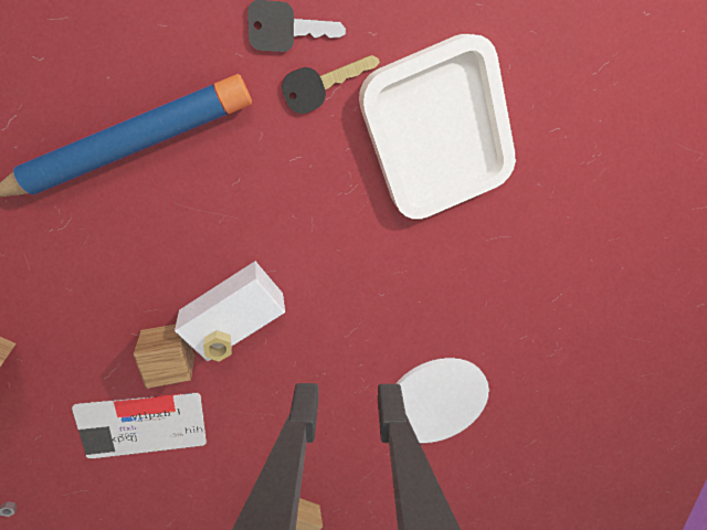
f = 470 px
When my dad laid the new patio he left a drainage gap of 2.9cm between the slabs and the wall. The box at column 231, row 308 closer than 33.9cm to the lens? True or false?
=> true
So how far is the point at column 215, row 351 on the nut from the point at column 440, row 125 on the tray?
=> about 19.8cm
